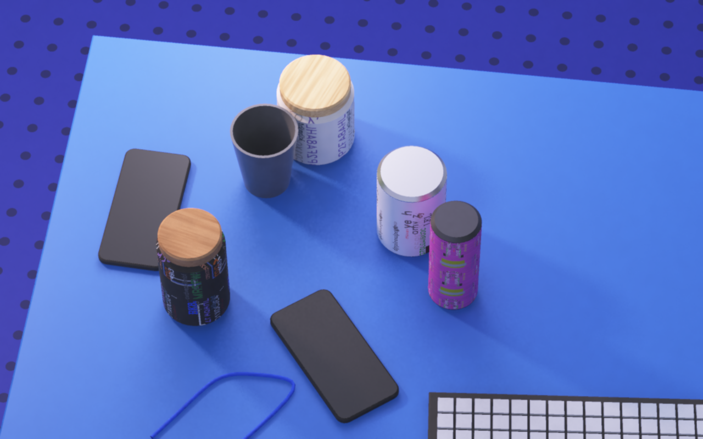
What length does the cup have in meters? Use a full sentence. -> The overall length of the cup works out to 0.1 m.
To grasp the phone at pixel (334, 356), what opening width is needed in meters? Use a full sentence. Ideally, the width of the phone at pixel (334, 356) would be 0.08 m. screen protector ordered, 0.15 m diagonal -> The width of the phone at pixel (334, 356) is 0.07 m.
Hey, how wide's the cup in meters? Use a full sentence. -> The cup measures 0.07 m across.
